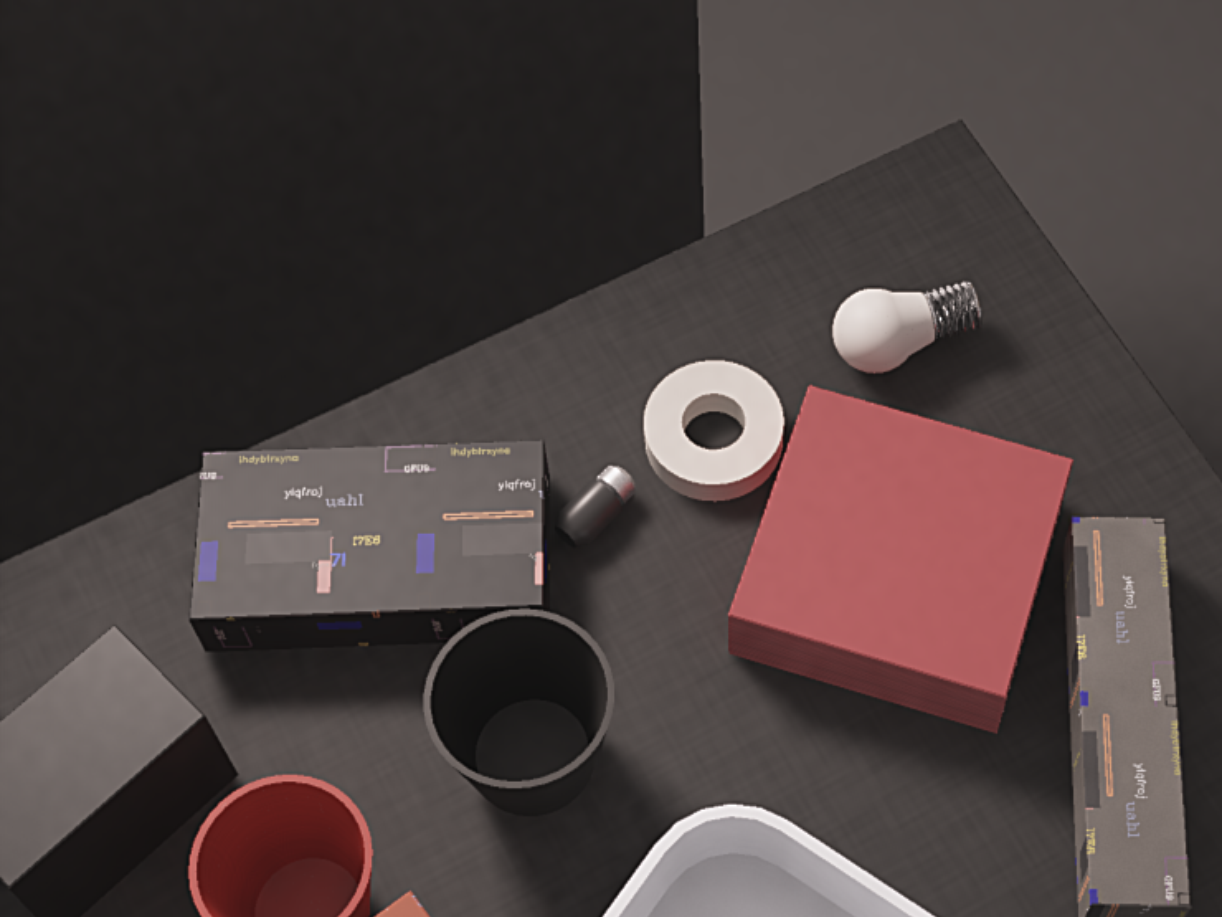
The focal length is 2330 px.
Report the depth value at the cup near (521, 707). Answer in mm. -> 1104 mm
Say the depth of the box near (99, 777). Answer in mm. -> 1007 mm
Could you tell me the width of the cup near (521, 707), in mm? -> 87 mm
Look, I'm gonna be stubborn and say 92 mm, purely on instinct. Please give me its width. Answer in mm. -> 87 mm
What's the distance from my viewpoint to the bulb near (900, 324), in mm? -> 1170 mm
